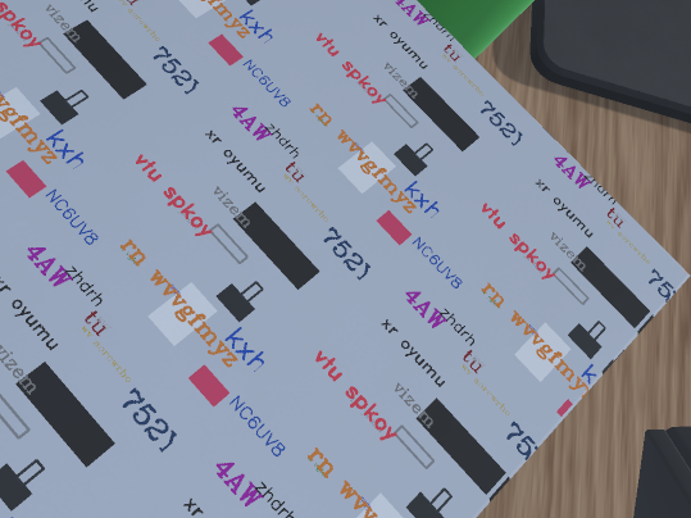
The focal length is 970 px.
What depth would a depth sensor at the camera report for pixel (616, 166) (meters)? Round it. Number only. 0.36
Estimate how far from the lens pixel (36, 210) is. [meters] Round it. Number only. 0.19
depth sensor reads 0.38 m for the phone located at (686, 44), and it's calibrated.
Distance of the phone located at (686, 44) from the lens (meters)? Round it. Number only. 0.38
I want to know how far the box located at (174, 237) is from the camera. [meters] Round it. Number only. 0.2
